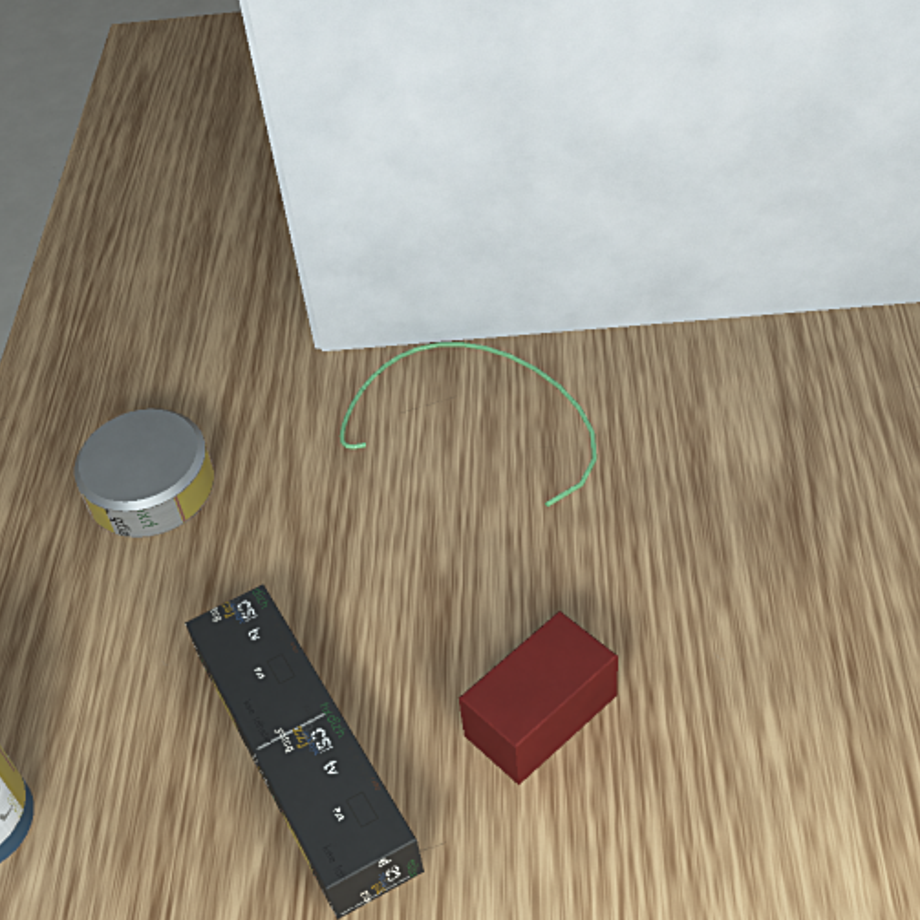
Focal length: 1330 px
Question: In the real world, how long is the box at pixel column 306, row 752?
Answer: approximately 0.181 m

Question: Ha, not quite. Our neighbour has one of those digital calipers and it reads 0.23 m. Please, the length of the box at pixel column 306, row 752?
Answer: 0.23 m

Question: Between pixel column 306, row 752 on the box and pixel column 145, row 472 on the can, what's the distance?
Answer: approximately 0.29 m

